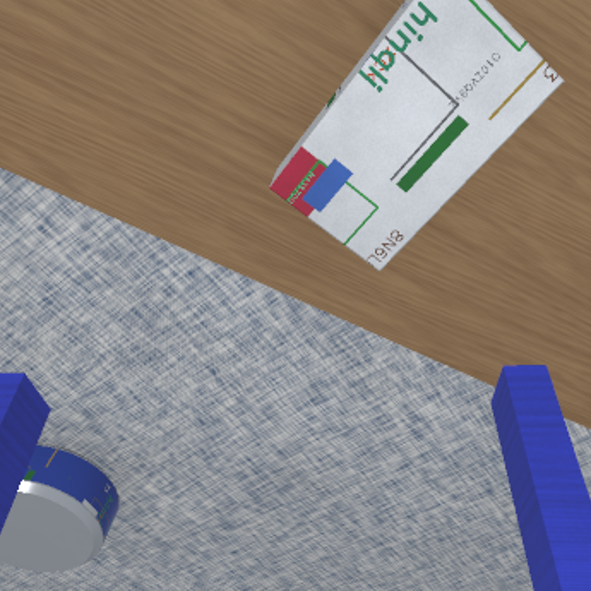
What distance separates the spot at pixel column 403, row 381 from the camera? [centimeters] Approximately 29.6 cm.
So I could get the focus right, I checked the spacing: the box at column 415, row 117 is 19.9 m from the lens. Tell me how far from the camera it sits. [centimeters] About 19.9 cm, going by the photo. Is 19.9 m a typo?
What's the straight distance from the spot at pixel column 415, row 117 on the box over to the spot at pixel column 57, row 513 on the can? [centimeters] Approximately 29.1 cm.
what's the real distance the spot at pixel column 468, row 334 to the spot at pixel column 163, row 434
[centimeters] Approximately 18.8 cm.
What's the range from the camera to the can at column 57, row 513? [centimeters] Approximately 32.5 cm.
